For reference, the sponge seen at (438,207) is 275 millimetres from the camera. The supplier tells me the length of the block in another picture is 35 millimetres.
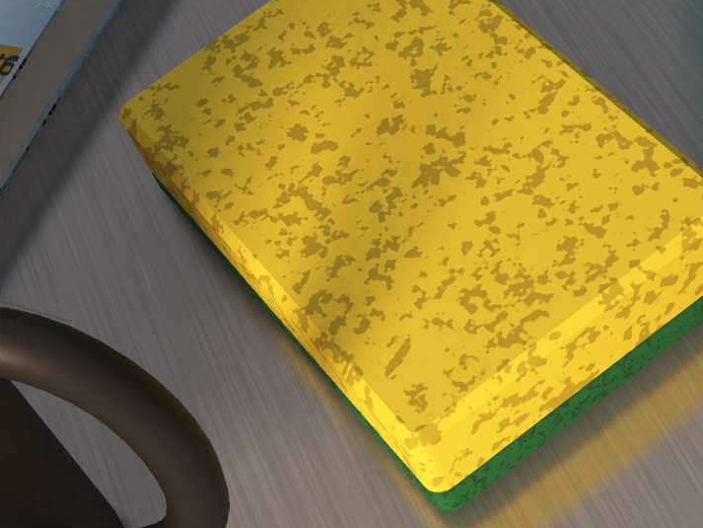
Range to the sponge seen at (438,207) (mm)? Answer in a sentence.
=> The camera depth at the sponge seen at (438,207) is 275 millimetres.
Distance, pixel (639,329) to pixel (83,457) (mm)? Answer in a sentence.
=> A straight line from pixel (639,329) to pixel (83,457) would be 89 millimetres long.
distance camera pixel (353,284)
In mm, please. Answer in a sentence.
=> The camera sees pixel (353,284) at a depth of 271 millimetres.
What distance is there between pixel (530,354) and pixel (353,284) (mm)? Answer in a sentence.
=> The vector from pixel (530,354) to pixel (353,284) has a length of 30 millimetres.
